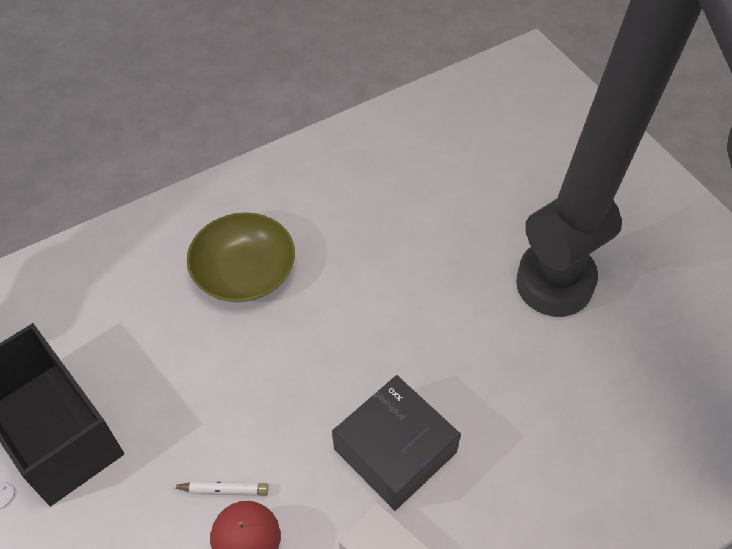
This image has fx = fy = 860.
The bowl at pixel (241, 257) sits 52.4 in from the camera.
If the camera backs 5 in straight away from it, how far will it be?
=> 57.4 in
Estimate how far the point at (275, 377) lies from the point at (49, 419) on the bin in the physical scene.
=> Roughly 12.3 in
